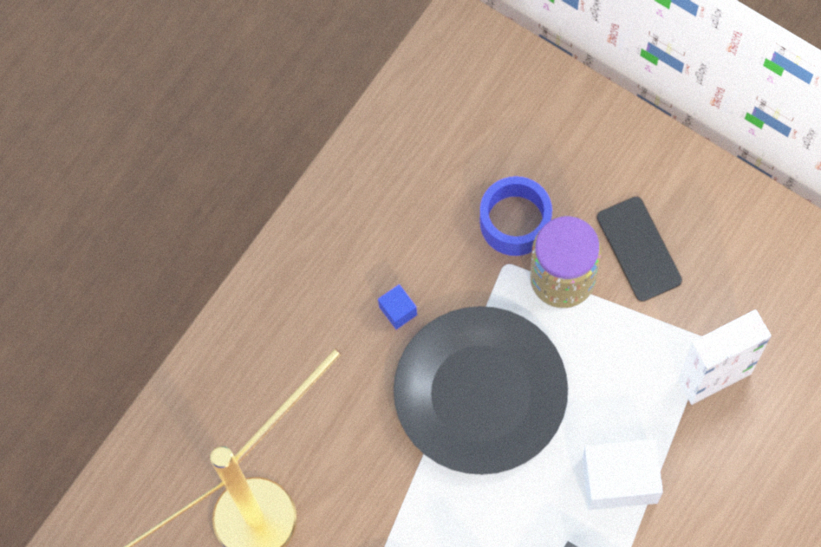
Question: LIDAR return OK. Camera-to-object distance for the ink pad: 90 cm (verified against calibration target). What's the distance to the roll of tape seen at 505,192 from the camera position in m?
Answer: 2.59

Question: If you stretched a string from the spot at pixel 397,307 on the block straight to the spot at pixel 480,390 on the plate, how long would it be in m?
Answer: 0.16

